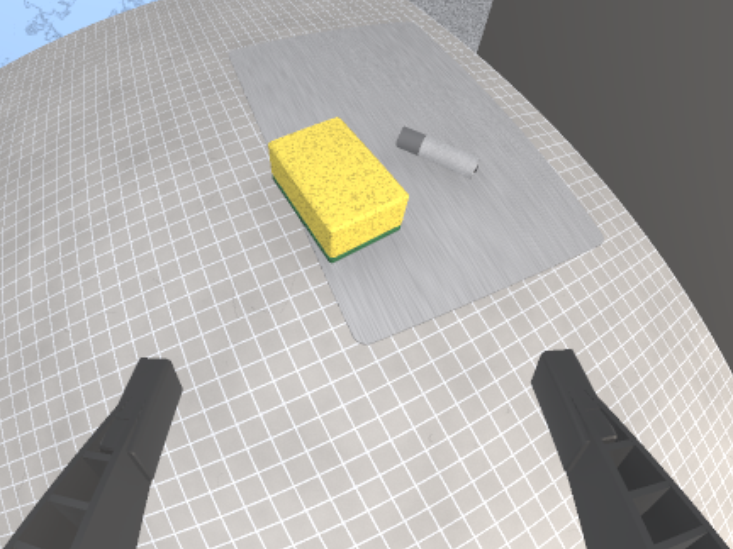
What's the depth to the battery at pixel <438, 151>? 30.9 cm.
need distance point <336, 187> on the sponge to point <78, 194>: 22.1 cm.
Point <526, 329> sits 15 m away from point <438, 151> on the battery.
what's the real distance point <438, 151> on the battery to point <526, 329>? It looks closer to 14.8 cm, so I'd double-check that 15 m.
